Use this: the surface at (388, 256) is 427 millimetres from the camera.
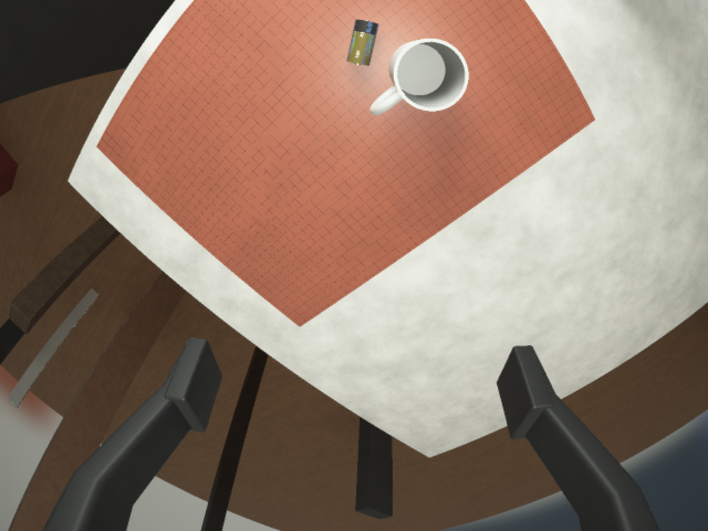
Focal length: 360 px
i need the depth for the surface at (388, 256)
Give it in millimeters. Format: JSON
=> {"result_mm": 427}
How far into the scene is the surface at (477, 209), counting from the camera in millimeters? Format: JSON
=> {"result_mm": 387}
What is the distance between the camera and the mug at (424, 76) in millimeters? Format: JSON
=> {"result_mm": 309}
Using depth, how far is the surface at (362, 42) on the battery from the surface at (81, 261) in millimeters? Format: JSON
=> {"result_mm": 1127}
